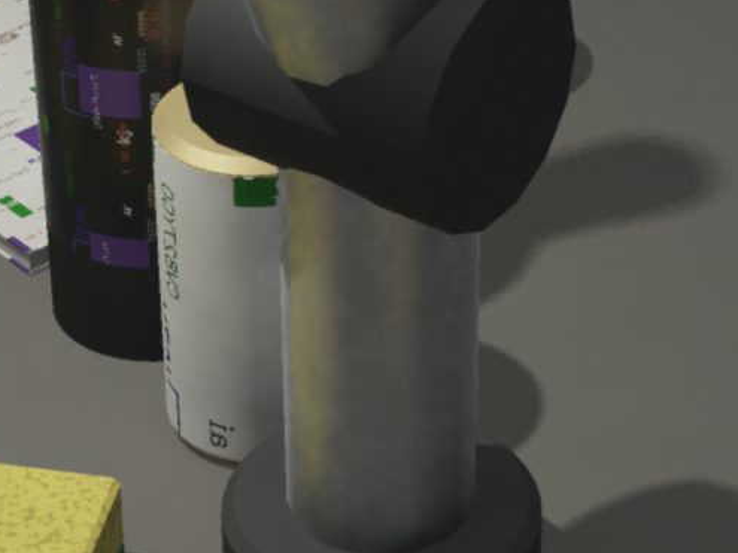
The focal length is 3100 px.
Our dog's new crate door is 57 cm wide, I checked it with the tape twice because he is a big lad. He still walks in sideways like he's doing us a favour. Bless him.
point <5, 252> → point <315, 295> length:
27 cm
